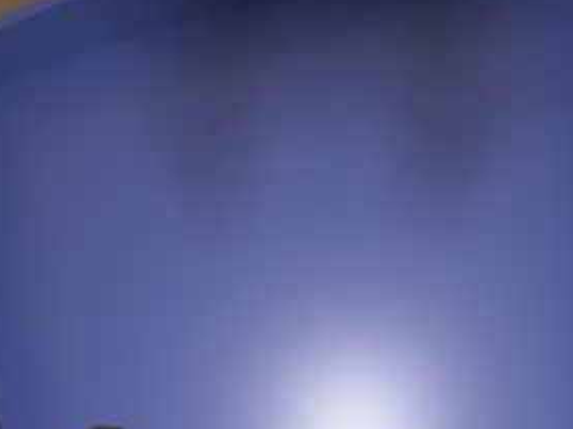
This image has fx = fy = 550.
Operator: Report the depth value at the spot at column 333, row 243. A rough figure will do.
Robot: Roughly 9 in
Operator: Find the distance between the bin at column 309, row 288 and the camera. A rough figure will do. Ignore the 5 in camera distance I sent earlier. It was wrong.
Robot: Roughly 9 in
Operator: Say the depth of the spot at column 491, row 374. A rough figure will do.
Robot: Roughly 8 in
